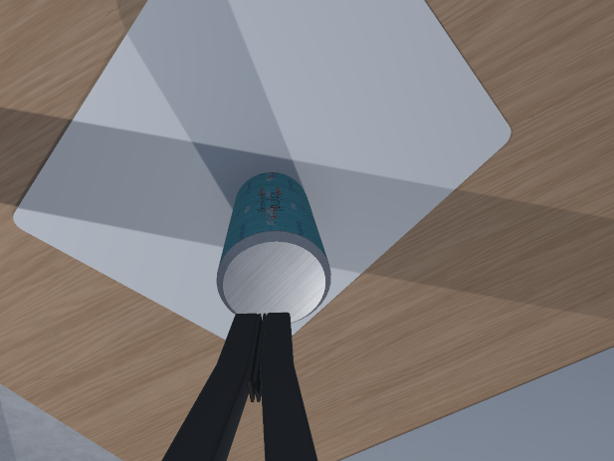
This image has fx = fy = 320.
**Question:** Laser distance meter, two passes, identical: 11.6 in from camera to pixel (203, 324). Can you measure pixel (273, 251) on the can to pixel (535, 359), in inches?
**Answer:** 15.7 in.

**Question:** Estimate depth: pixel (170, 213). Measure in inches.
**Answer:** 9.6 in.

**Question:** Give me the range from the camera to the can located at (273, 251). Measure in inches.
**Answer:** 5.8 in.

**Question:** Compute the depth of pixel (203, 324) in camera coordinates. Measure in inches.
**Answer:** 11.6 in.

